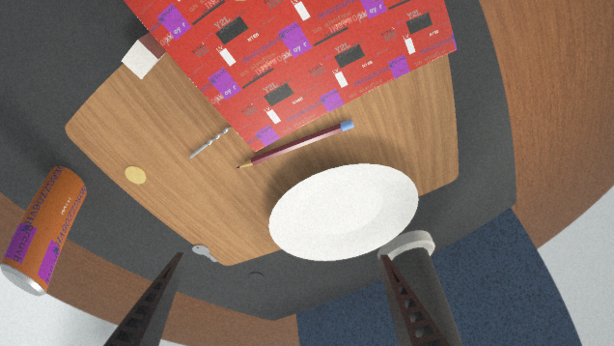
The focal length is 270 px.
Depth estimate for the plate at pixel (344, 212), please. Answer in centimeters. 30.4 centimetres
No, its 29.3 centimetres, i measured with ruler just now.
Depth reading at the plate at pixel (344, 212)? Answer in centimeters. 29.3 centimetres
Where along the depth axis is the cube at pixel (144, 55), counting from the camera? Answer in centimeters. 13.9 centimetres
